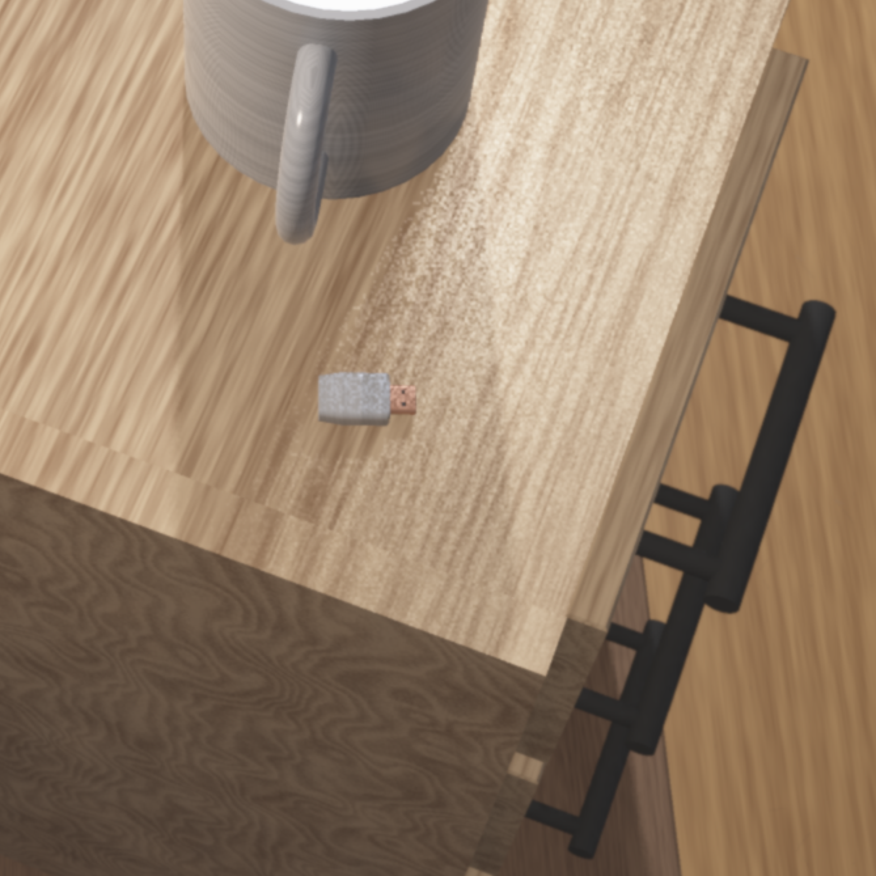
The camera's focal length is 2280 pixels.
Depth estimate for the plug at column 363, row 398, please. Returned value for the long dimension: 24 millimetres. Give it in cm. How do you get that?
True span ≈ 2.4 cm (as stated)
Opposite edges: (318, 398), (415, 398)
Span in pixels = 415 − 318 = 97 px
Depth = focal length × true span ÷ span in pixels = 2280 × 2.4 ÷ 97 = 56.4 cm
